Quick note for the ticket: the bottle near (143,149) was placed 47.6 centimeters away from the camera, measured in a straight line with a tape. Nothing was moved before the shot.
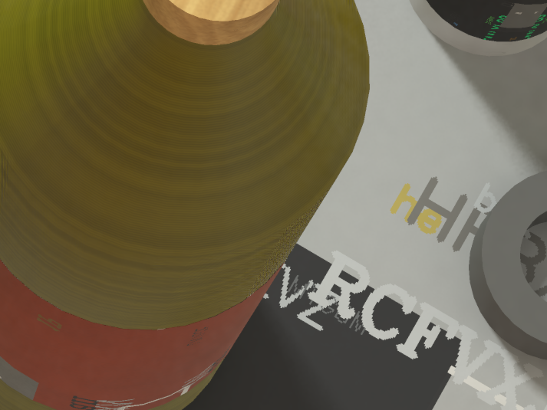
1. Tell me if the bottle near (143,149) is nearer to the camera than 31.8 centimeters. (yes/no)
No
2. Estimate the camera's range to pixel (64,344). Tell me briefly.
It's 57 centimeters away.
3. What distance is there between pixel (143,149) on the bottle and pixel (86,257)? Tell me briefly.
It comes to 3.6 centimeters.
